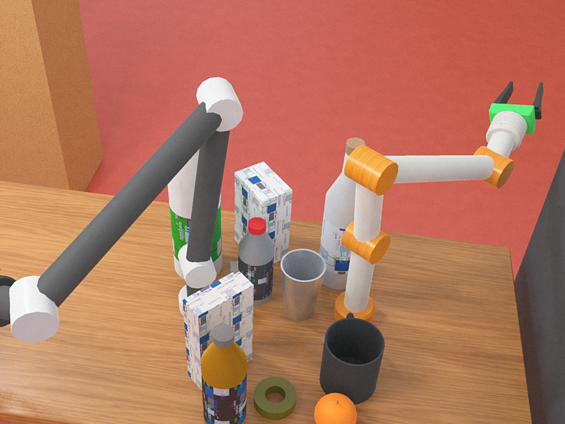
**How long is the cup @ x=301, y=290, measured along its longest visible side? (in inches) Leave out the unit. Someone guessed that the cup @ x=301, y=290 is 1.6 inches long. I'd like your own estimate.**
5

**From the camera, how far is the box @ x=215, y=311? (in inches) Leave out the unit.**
40.5

